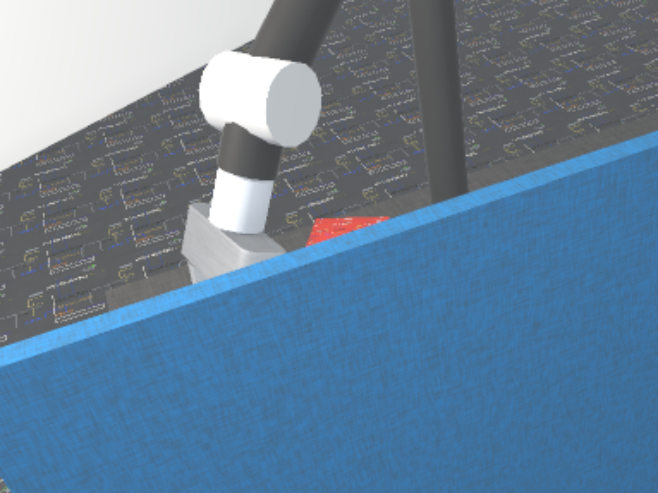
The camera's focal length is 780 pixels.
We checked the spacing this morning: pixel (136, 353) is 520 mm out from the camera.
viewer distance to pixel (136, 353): 520 mm
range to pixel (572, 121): 3186 mm
